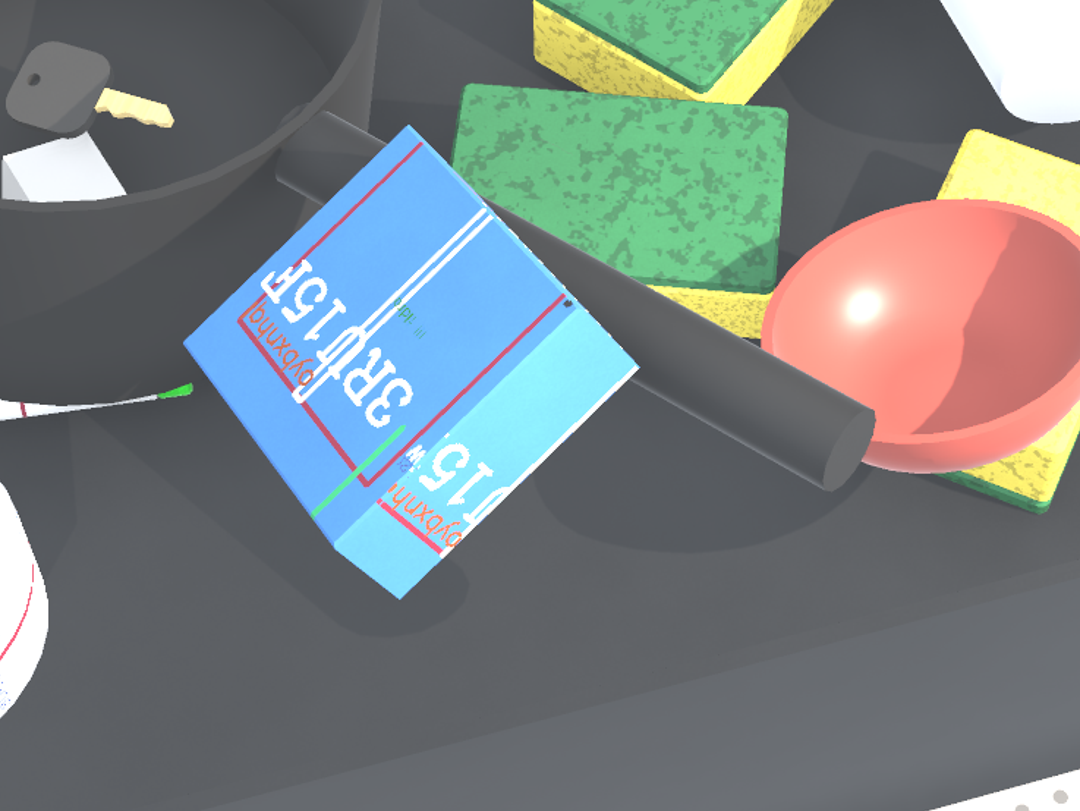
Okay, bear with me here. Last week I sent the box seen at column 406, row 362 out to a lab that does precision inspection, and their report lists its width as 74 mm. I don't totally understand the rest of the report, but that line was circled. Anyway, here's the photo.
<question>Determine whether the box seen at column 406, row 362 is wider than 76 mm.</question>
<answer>nope</answer>
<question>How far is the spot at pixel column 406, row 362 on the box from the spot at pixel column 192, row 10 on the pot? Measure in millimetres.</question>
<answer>Straight line: 230 mm.</answer>
